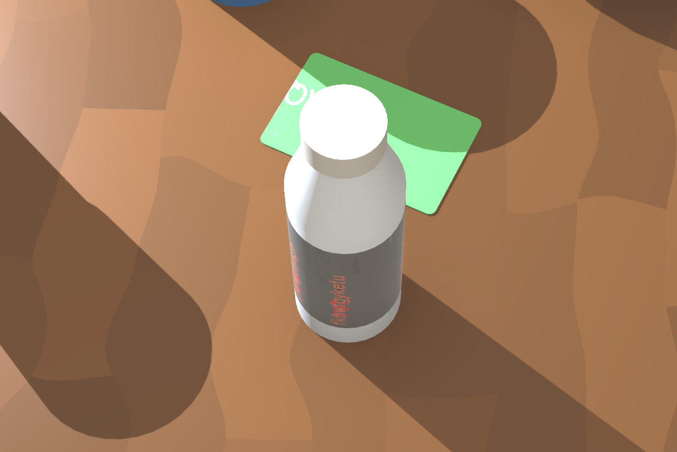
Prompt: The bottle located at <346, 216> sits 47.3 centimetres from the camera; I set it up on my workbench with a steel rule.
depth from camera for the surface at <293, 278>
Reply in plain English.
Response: 54.3 centimetres from the camera.

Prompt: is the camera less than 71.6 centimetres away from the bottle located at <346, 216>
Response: Yes

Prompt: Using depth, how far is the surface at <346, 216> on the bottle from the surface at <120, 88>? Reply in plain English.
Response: I get 17.6 centimetres.

